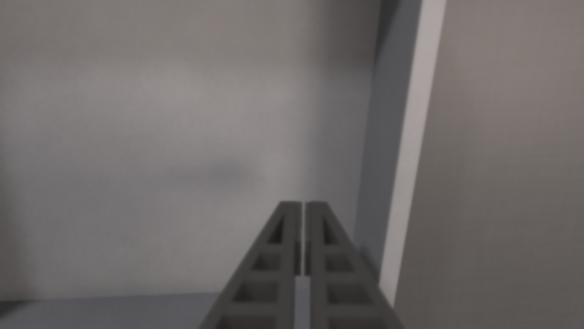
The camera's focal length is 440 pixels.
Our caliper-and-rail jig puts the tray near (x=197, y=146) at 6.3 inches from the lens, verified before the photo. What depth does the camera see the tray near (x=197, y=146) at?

6.3 inches

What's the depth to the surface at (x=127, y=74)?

approx. 5.8 inches

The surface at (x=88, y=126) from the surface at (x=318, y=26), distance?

approx. 3.4 inches

